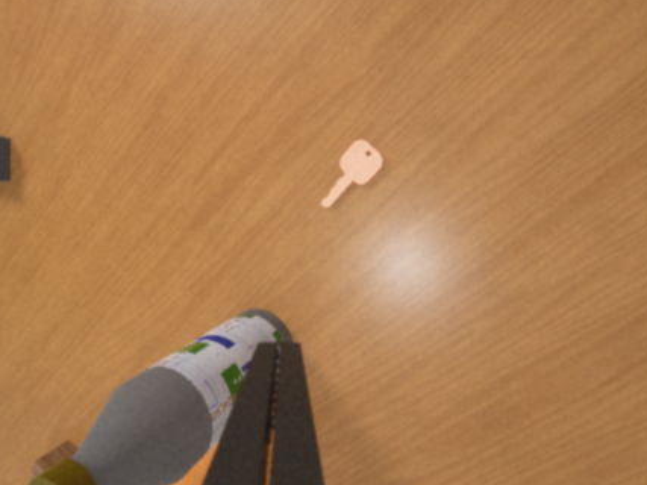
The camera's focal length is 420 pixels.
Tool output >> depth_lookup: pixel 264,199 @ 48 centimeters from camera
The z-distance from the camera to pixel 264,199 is 48 centimeters.
